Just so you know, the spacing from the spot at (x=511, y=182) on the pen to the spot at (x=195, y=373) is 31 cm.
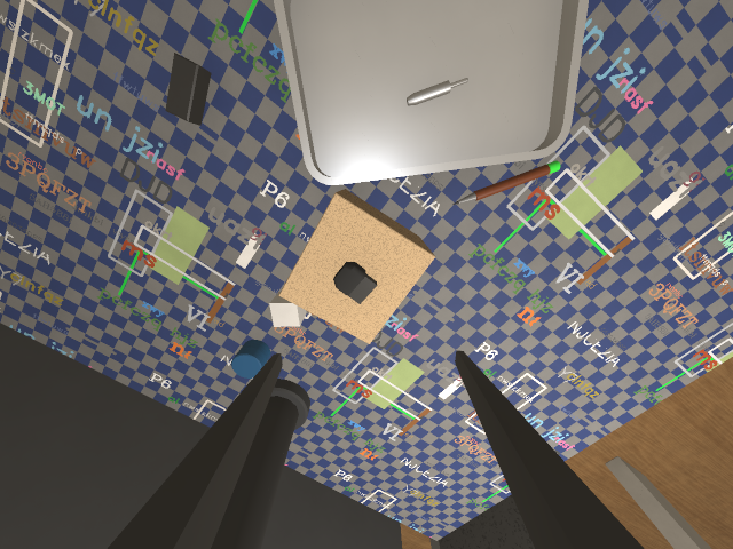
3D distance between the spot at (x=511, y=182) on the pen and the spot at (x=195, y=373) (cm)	31
